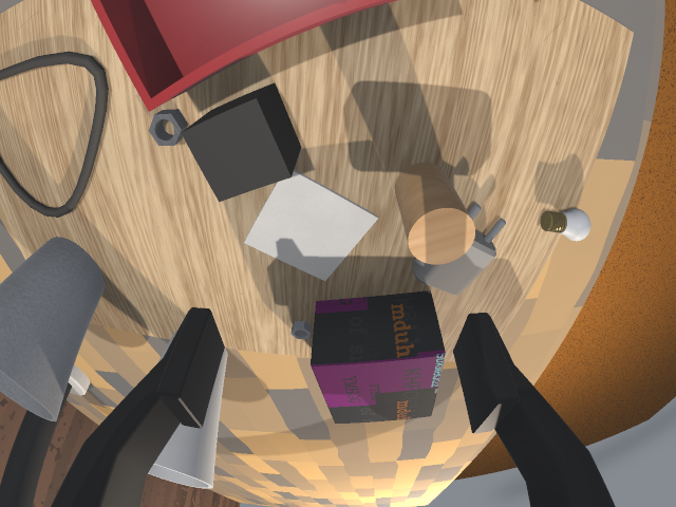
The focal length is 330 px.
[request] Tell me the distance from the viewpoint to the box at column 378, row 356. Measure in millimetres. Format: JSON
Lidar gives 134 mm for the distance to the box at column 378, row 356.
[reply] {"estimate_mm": 134}
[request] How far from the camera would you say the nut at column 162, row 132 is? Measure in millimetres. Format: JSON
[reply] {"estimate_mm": 106}
